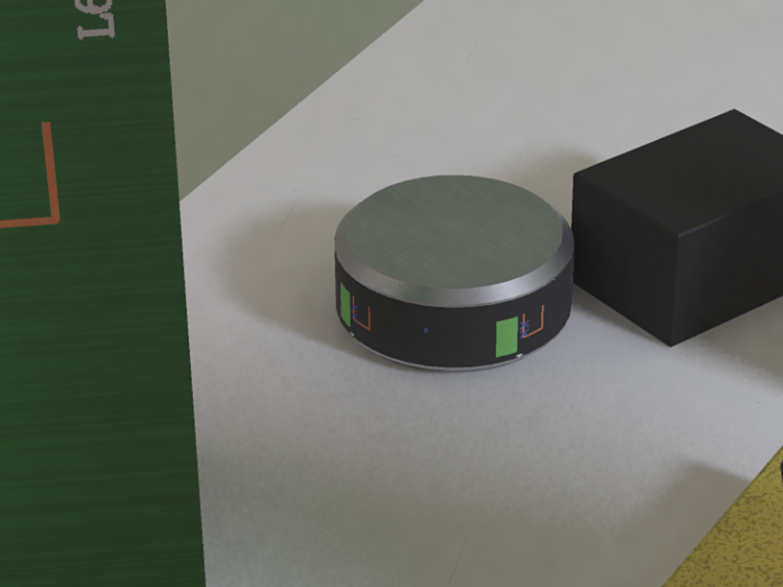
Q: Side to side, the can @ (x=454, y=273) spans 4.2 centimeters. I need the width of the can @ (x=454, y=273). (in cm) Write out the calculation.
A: Physical size = 4.2 cm (from the question)
No estimate is needed, so the answer is 4.2 cm.
